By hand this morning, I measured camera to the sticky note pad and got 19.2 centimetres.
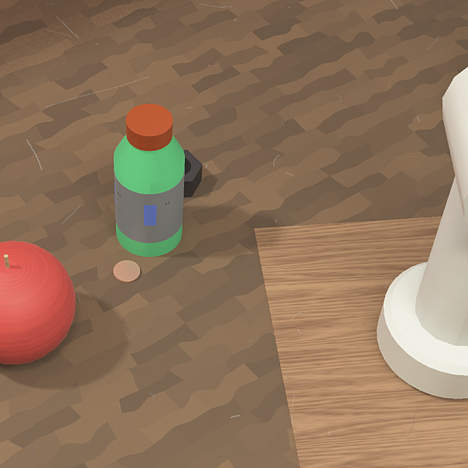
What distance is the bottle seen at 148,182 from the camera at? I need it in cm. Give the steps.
True size ≈ 4.5 cm
Edge pixels: (114, 180), (183, 180)
Size in the image = 183 − 114 = 69 px
Focal length ≈ 1090 px
Depth = focal length × true size / size in the image = 1090 × 4.5 / 69 = 71.1 cm
